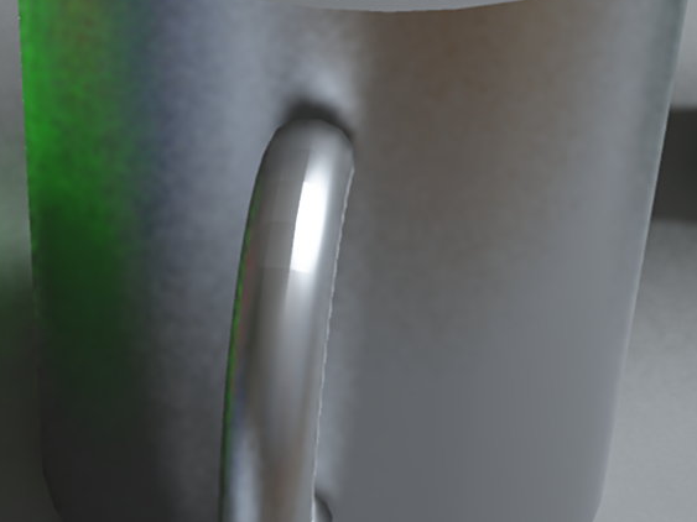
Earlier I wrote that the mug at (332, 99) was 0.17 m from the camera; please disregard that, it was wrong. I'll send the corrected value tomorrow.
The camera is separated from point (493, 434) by 0.26 m.
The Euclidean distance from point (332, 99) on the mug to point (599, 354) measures 0.06 m.
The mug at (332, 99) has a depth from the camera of 0.22 m.
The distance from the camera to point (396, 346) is 0.25 m.
